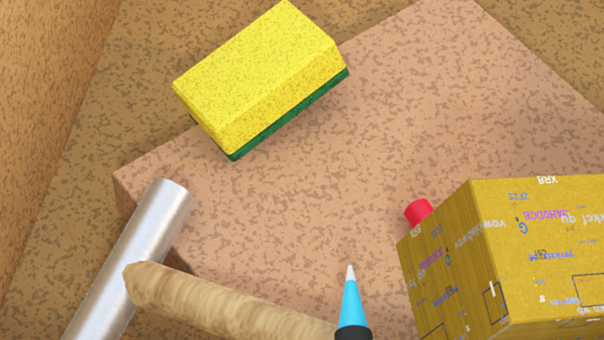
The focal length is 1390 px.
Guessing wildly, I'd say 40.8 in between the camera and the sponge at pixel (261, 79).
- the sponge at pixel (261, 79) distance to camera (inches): 30.7
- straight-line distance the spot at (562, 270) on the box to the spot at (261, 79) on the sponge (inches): 9.4
